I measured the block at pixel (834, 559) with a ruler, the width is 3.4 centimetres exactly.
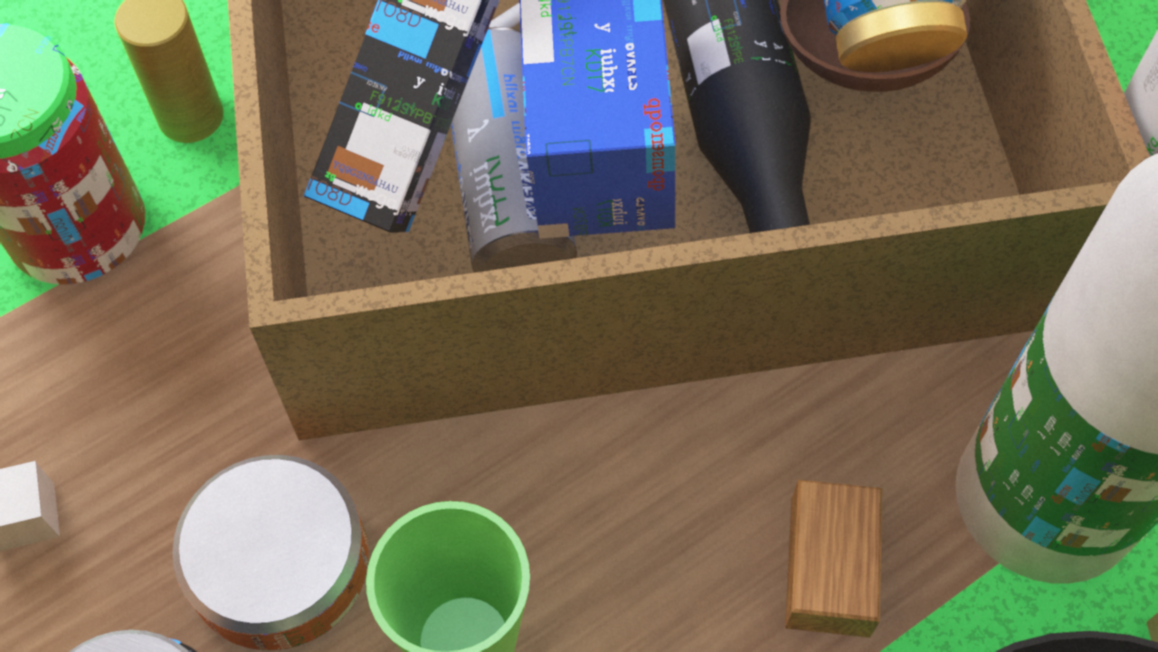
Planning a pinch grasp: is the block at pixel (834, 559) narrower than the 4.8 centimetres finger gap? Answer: yes
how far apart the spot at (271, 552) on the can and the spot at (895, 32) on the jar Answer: ~31.4 centimetres
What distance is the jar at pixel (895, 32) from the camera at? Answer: ~58.6 centimetres
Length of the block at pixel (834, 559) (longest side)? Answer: ~5.6 centimetres
